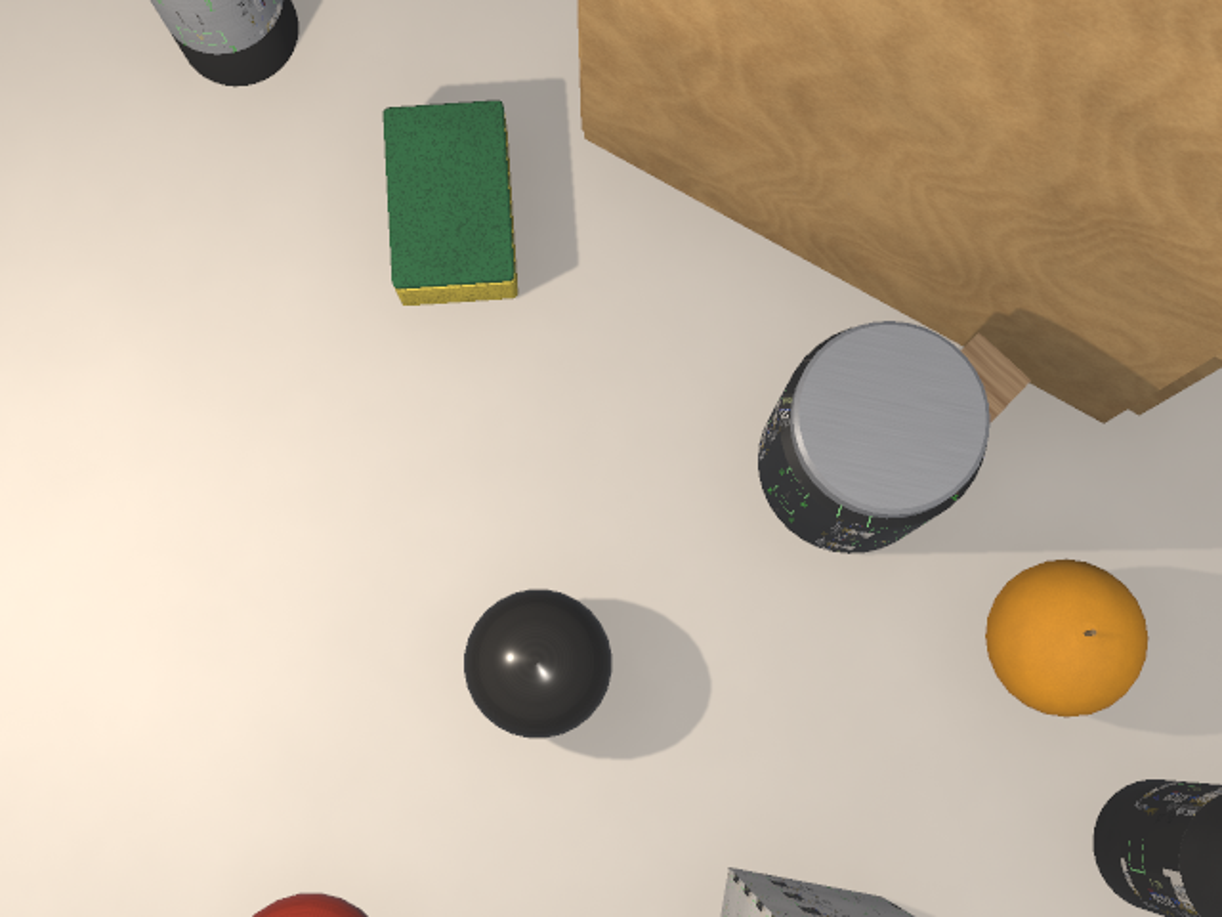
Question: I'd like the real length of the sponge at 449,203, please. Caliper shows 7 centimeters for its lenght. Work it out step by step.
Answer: Physical size = 7.0 cm, as given
So the length is 7.0 cm.
